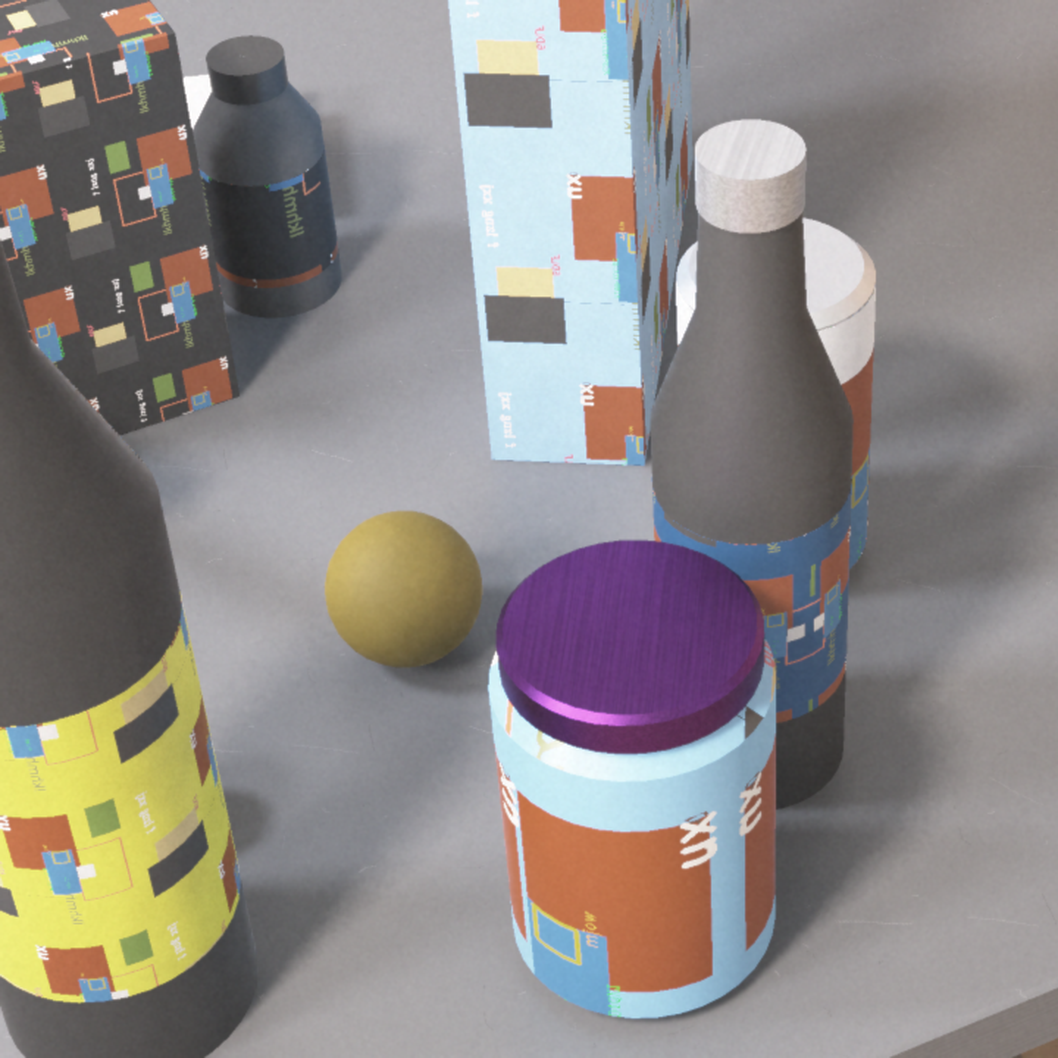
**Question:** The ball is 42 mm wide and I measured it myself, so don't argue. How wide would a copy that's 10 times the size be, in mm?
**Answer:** 420 mm

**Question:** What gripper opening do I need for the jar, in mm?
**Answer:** 63 mm

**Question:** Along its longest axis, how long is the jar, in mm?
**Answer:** 115 mm

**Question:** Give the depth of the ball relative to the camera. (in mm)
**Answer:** 657 mm

